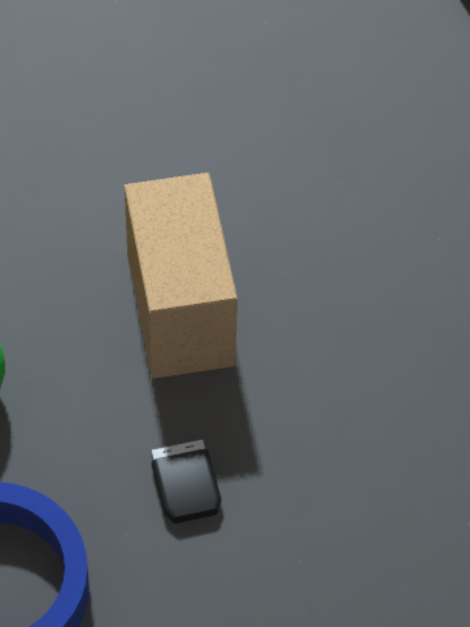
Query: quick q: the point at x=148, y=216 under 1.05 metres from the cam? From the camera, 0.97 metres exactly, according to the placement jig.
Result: Yes
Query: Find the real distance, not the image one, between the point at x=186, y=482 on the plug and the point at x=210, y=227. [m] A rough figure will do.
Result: Approx. 0.12 metres
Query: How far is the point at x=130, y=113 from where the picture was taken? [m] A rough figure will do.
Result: Approx. 1.08 metres
